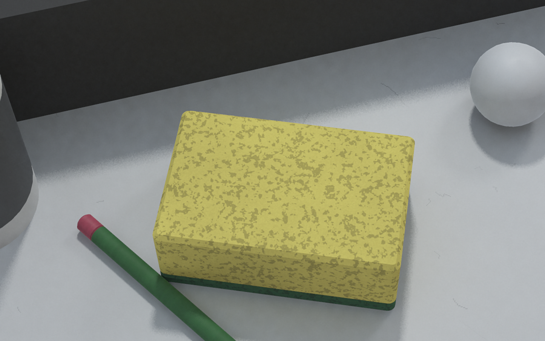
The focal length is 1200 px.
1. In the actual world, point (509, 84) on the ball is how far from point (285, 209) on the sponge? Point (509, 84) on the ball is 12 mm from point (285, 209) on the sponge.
That 12 mm doesn't fit this picture. I'd estimate 12.3 centimeters.
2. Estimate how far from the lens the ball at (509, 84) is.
55 centimeters
